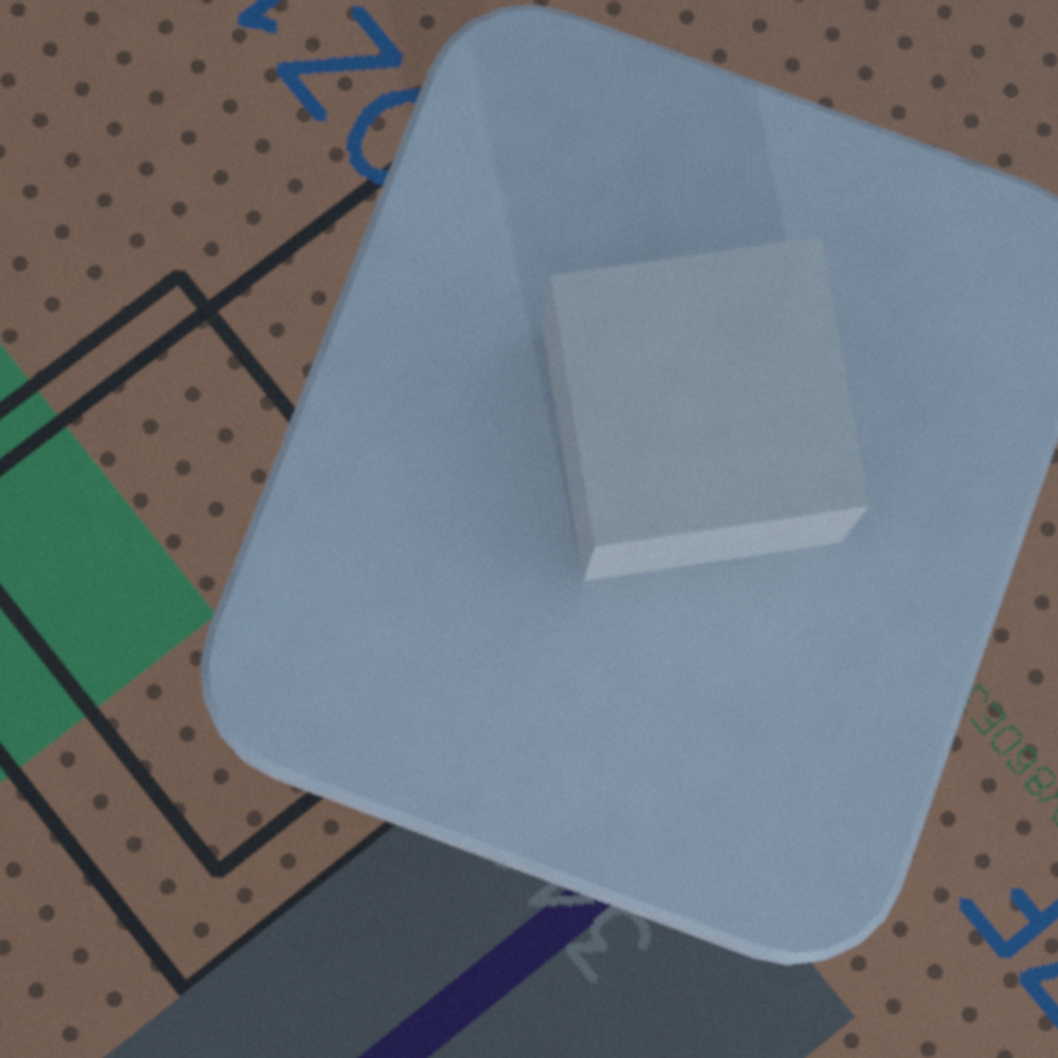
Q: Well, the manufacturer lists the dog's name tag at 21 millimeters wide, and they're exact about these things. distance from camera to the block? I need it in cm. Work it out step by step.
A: True span ≈ 3.0 cm
Endpoints: (561, 430), (846, 384)
Apparent span = √((846 − 561)² + (430 − 384)²) = 289 px
Focal length ≈ 2960 px
Distance = focal length × true span / apparent span = 2960 × 3.0 / 289 = 30.7 cm
